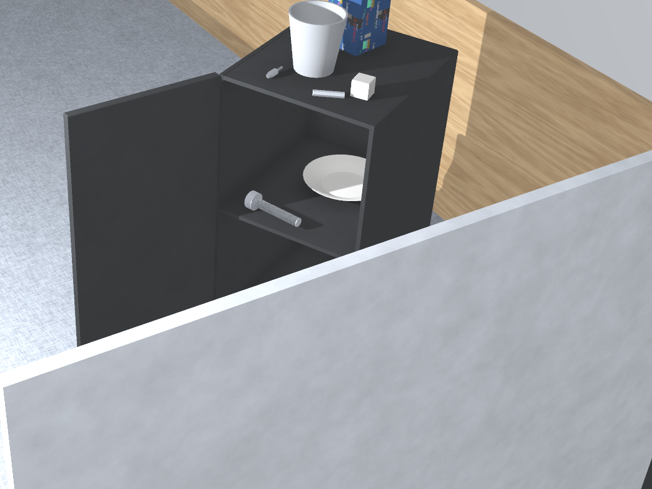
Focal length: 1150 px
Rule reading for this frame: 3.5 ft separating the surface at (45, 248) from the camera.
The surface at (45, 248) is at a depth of 3.5 ft.
